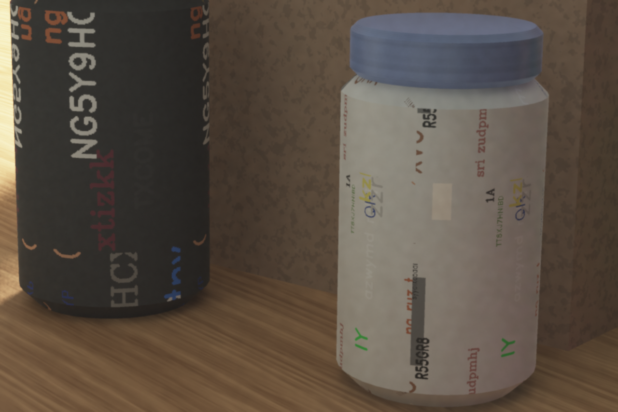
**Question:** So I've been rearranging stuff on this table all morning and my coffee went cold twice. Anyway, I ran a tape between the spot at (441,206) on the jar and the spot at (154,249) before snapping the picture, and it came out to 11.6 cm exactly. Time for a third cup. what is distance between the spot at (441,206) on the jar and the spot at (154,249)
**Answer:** 11.6 cm

